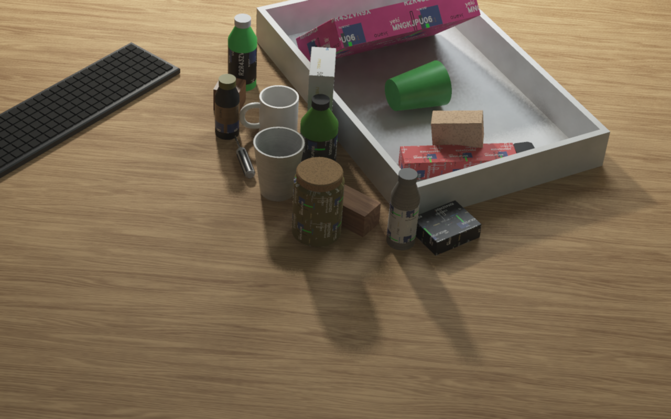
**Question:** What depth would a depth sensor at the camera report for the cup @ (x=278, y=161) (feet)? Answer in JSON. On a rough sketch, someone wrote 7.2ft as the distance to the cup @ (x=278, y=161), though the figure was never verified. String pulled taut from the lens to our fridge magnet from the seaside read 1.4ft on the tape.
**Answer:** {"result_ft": 7.3}

